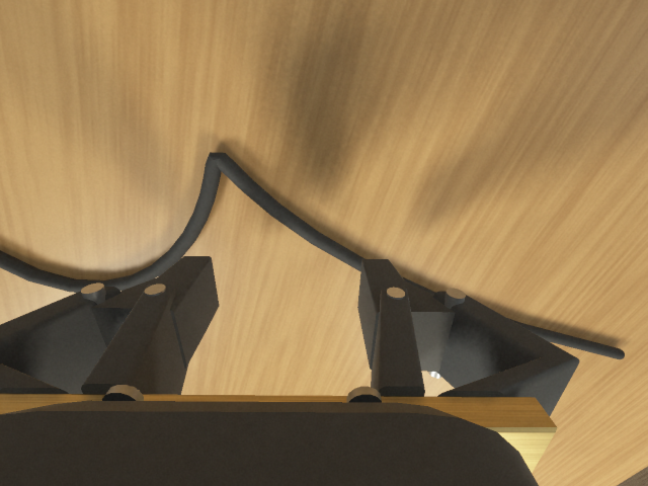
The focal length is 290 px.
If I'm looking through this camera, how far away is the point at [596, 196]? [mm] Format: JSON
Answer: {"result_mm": 108}
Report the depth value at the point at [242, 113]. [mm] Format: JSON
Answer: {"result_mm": 92}
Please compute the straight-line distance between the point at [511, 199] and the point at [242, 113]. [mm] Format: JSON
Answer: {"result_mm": 101}
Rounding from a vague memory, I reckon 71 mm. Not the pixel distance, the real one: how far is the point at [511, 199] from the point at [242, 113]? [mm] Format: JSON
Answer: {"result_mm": 101}
